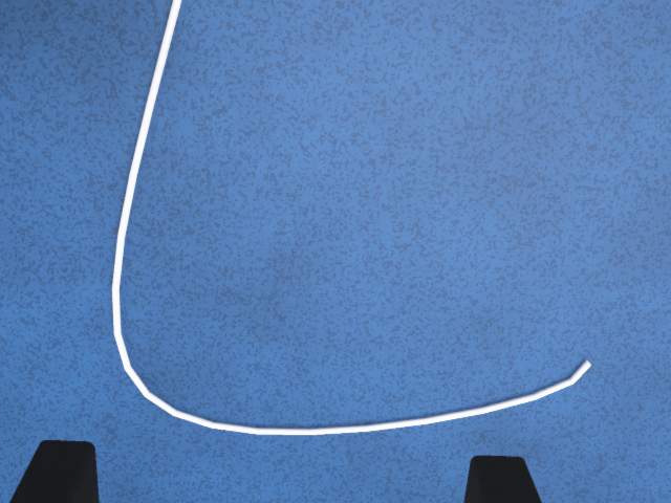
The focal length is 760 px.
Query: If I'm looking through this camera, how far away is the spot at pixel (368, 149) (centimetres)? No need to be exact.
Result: approx. 33 cm
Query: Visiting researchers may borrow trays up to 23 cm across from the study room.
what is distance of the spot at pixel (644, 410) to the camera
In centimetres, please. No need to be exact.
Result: approx. 38 cm
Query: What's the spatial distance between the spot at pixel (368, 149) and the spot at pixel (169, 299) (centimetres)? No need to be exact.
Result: approx. 11 cm
